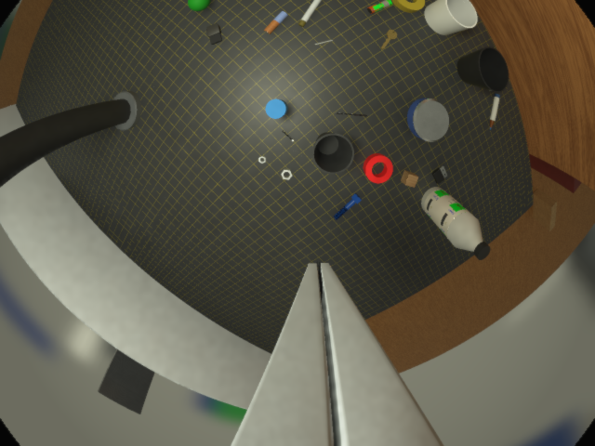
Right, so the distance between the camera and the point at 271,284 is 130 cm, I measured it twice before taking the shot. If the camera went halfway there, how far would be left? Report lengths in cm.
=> 65
